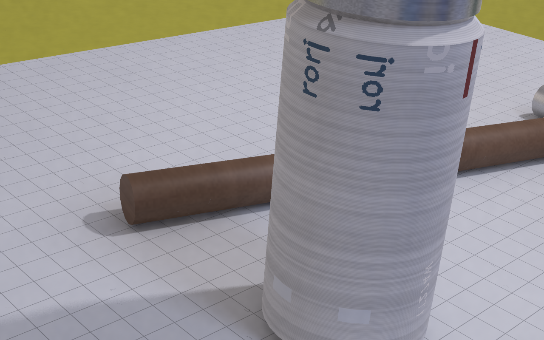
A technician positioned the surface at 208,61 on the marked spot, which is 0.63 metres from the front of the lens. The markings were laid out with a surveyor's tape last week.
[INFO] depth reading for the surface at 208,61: 0.63 metres
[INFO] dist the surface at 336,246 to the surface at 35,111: 0.3 metres
